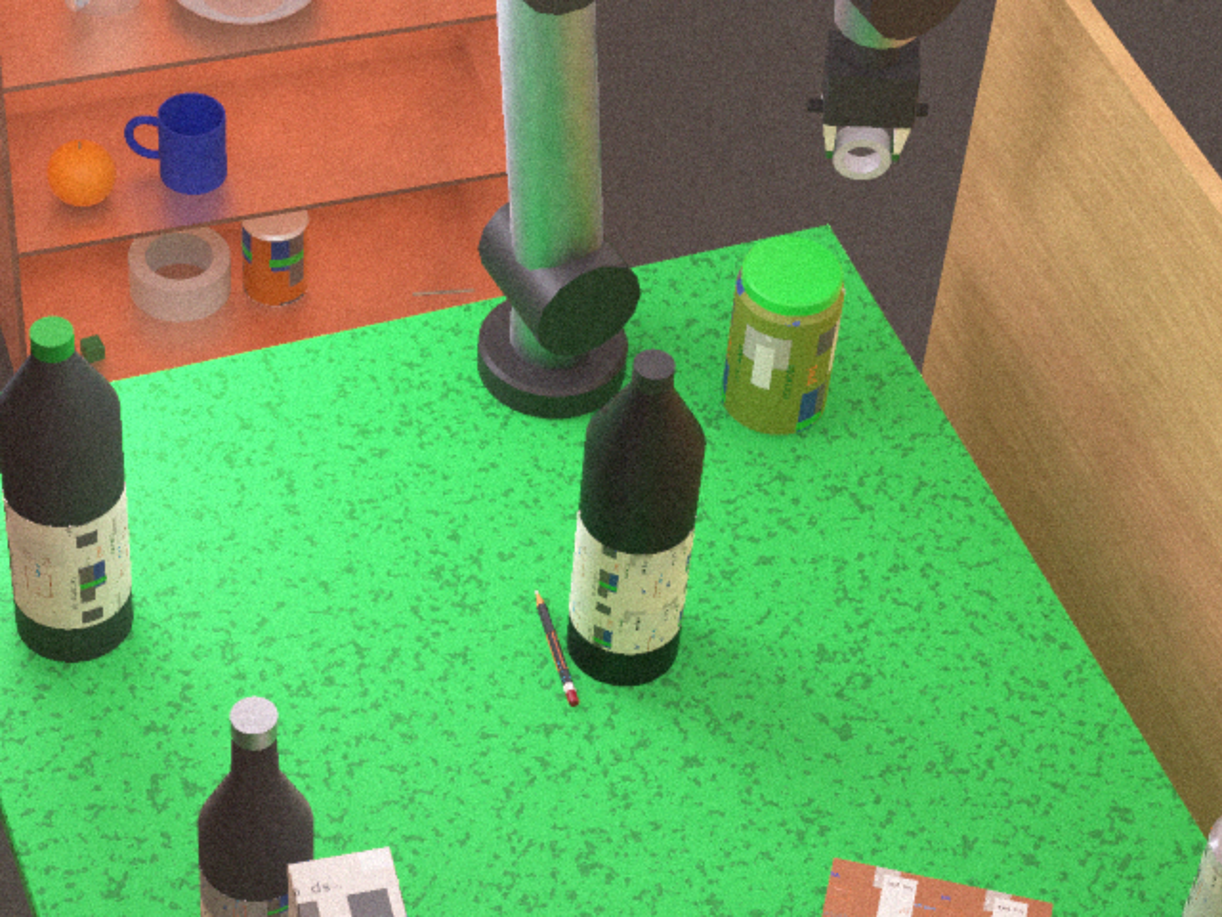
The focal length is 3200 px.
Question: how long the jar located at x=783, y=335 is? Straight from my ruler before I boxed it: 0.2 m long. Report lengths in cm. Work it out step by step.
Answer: True span = 20.0 cm, as given
Answer: 20.0 cm
